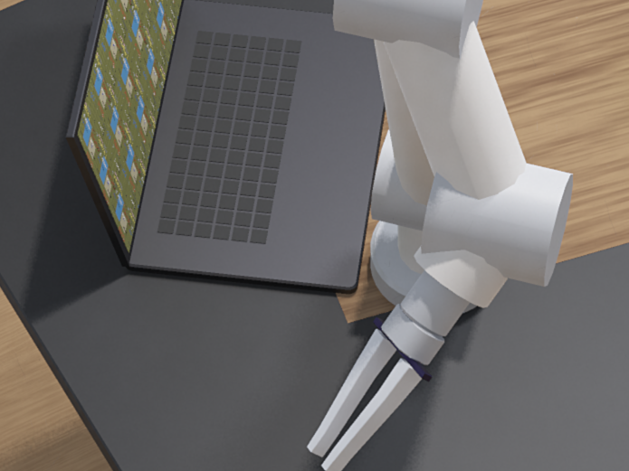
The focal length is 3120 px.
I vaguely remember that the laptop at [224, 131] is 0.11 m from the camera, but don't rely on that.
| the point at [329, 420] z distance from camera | 2.73 m |
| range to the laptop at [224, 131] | 3.23 m |
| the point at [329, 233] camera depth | 3.16 m |
